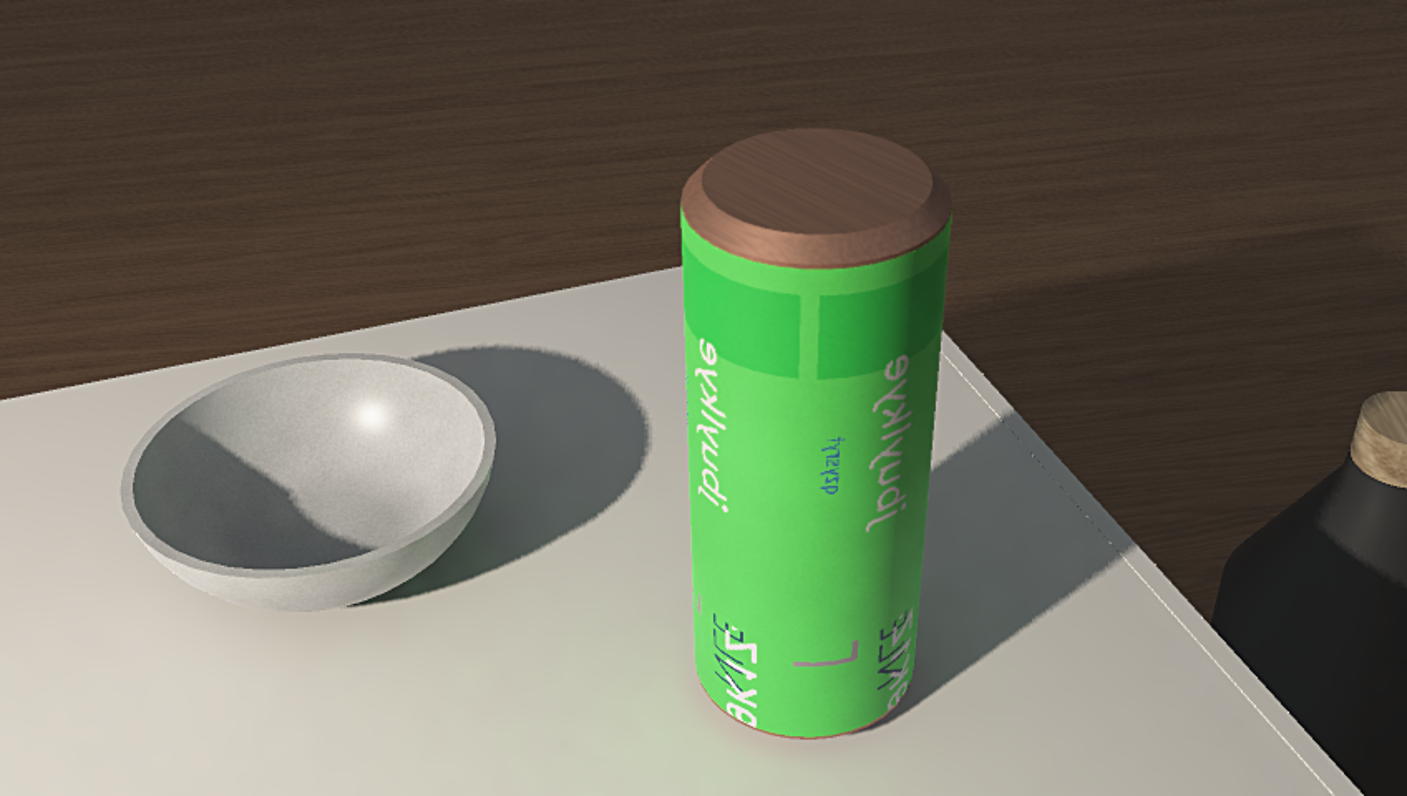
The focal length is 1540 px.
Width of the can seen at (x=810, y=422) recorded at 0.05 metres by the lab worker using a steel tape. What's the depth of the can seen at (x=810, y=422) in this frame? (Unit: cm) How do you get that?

True span ≈ 5.0 cm, as given
Edge pixels: (689, 433), (933, 433)
Apparent span = 933 - 689 = 244 px
Distance from the camera = focal length * true span / apparent span = 1540 * 5.0 / 244 = 31.6 cm
